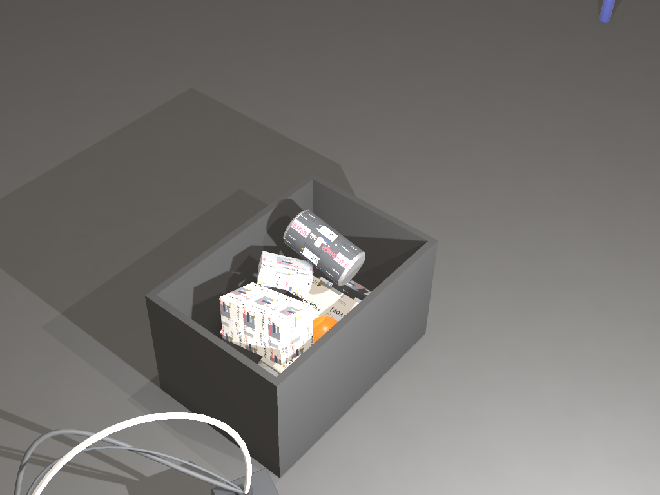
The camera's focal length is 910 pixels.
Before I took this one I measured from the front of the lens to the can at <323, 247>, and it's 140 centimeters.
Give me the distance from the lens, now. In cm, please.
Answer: The camera is 140 centimetres from the can at <323, 247>.
